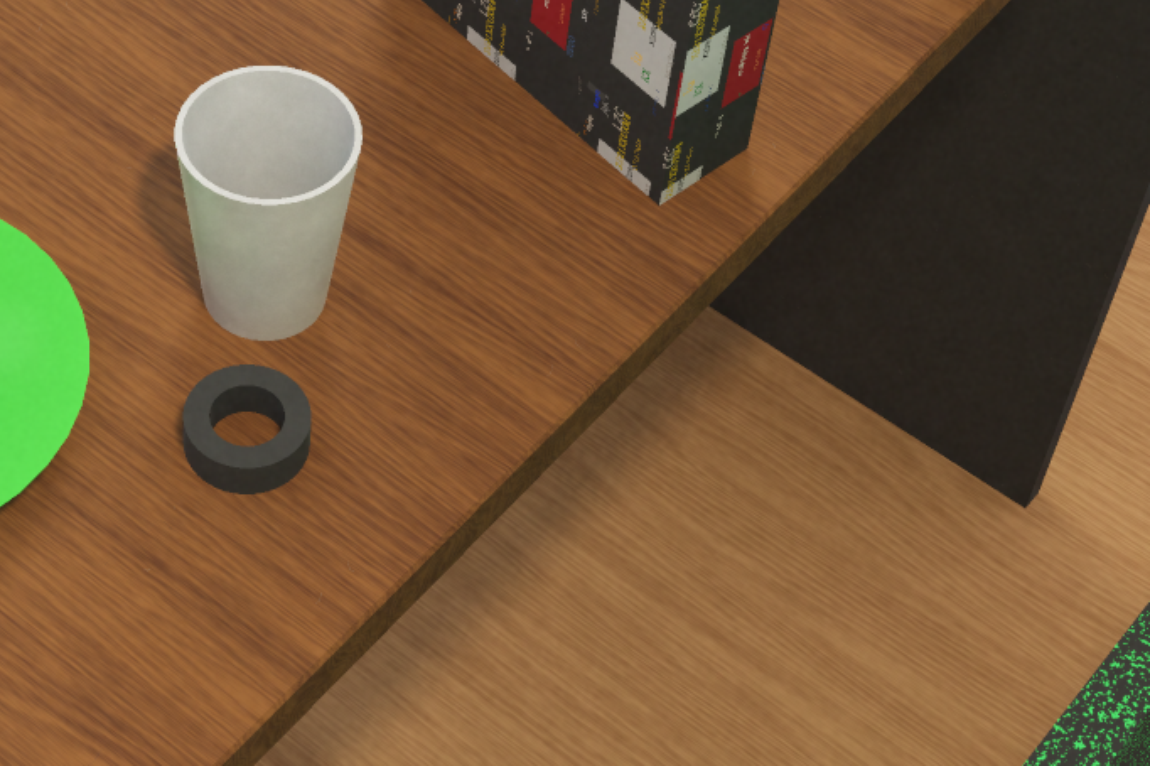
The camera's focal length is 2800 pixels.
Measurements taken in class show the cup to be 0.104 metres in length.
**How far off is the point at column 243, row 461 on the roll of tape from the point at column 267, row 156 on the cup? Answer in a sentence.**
The point at column 267, row 156 on the cup and the point at column 243, row 461 on the roll of tape are 0.121 metres apart.

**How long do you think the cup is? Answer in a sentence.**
Along its longest axis, the cup measures 0.104 metres.

